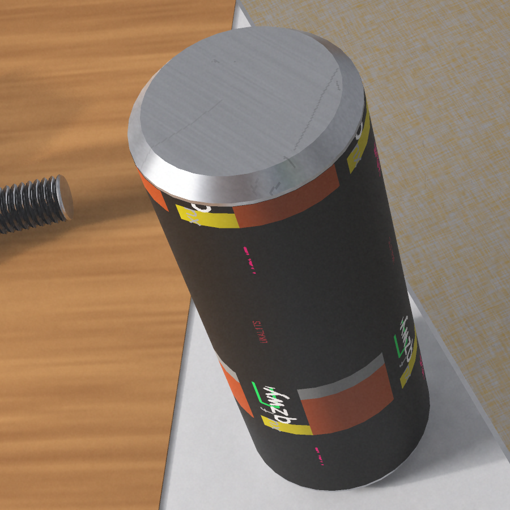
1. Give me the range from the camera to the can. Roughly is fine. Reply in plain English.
Its depth is about 12 in.
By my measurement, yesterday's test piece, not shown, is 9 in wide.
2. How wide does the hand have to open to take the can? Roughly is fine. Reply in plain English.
My estimate is 2 in.
